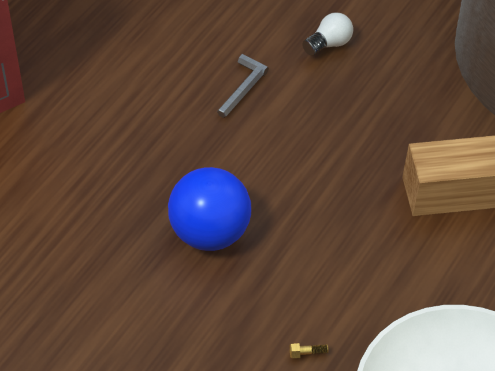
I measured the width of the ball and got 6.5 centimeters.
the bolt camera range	97.9 centimeters
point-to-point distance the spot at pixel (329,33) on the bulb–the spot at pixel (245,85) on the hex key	9.1 centimeters
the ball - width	6.5 centimeters
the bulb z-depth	115.9 centimeters
